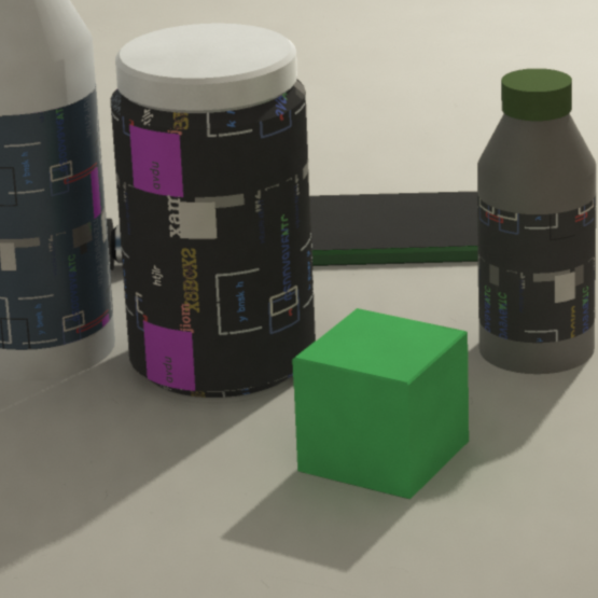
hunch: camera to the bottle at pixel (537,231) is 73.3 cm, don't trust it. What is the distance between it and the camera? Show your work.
Actual size ≈ 13.2 cm
Opposite edges: (537, 68), (537, 373)
Size in the image = 373 - 68 = 305 px
Focal length ≈ 2210 px
Distance from the camera = focal length × actual size / size in the image = 2210 × 13.2 / 305 = 95.6 cm
